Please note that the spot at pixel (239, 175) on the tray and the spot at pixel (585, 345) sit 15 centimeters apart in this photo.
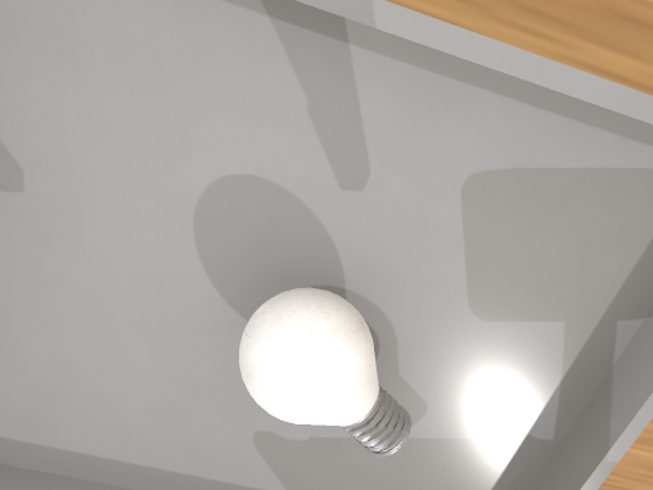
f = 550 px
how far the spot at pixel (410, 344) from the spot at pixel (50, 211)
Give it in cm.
~14 cm

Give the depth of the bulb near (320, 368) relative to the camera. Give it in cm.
~16.5 cm

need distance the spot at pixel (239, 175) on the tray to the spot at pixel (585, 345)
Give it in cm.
15 cm

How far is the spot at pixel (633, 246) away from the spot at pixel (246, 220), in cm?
~13.9 cm

